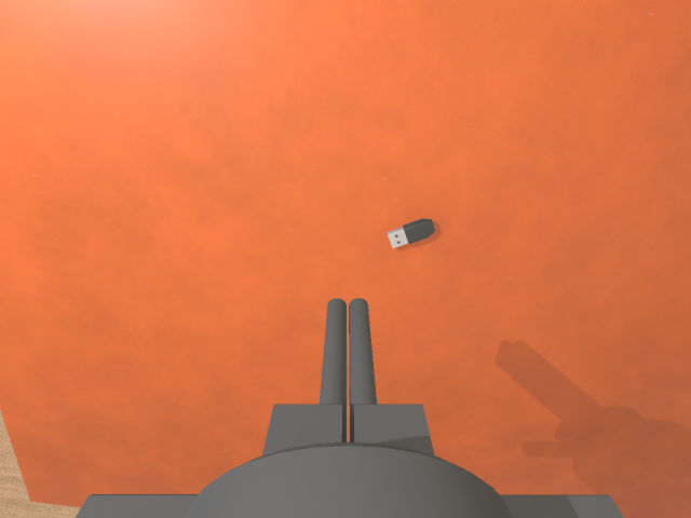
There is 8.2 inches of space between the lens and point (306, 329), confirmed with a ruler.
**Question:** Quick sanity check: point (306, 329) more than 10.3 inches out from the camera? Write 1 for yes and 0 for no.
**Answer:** 0

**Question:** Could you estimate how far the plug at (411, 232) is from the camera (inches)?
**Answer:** 6.8 inches

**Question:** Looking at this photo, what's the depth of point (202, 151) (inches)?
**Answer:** 6.3 inches

